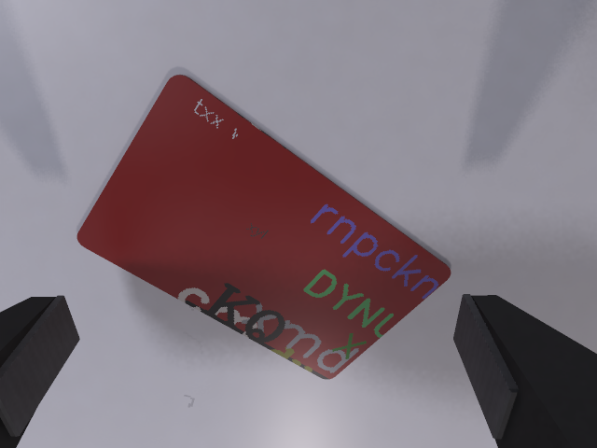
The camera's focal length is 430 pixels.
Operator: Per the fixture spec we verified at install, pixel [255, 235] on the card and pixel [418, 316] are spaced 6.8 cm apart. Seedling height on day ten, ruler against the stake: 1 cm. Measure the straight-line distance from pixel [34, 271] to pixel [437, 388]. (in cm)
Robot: 16 cm.
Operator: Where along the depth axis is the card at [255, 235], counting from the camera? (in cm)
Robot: 14.2 cm.
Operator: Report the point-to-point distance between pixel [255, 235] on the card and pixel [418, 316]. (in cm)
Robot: 6.8 cm.
